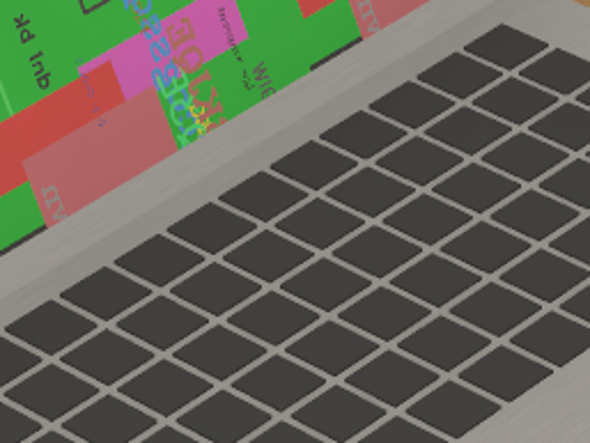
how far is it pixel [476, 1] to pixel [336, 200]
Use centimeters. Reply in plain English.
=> A straight line from pixel [476, 1] to pixel [336, 200] would be 10.1 centimeters long.
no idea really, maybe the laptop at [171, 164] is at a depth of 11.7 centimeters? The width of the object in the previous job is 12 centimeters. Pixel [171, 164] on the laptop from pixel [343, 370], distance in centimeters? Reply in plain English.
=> The distance from pixel [171, 164] on the laptop to pixel [343, 370] is 9.2 centimeters.
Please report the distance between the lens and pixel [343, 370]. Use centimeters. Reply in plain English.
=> The distance between the lens and pixel [343, 370] is 108.7 centimeters.
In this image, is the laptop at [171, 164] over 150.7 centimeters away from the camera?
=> no
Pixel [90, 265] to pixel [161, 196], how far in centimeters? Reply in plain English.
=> Taking depth into account, pixel [90, 265] and pixel [161, 196] are 3.3 centimeters apart.
